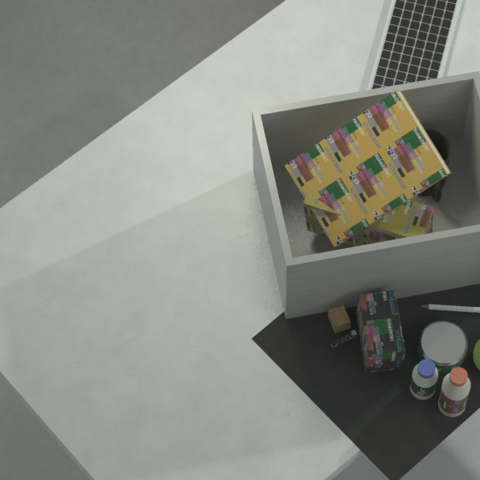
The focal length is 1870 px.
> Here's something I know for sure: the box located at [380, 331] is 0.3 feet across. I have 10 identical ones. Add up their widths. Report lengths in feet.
That comes to 3 feet.
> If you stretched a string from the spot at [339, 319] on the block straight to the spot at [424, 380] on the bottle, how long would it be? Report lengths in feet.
0.8 feet
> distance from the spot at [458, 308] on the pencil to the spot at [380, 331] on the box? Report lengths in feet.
Straight line: 0.7 feet.
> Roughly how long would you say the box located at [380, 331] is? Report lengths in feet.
0.6 feet end to end.
